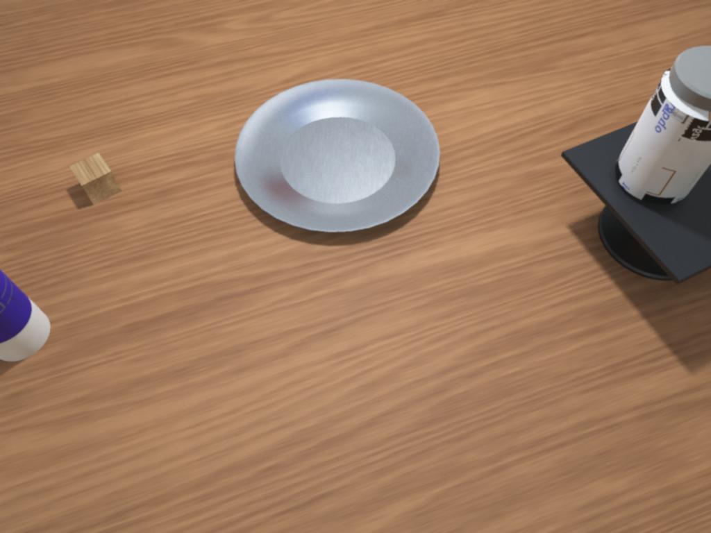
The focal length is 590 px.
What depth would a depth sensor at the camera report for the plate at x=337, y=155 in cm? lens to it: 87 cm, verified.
87 cm
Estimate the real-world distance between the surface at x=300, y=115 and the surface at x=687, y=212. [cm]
roughly 54.8 cm
